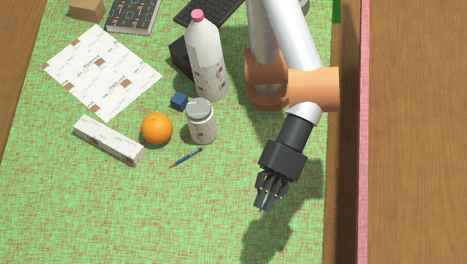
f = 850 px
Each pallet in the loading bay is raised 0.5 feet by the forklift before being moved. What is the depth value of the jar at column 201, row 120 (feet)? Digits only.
7
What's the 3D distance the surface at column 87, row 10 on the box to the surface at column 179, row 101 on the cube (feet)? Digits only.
1.4
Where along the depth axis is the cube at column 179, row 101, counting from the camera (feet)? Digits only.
7.5
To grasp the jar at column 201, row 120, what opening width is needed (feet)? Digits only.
0.2
